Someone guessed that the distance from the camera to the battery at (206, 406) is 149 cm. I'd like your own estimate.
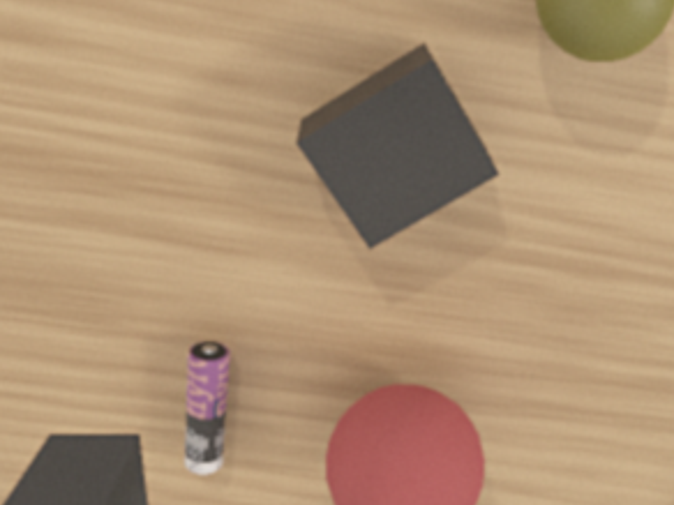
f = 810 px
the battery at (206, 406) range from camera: 29 cm
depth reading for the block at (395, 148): 24 cm
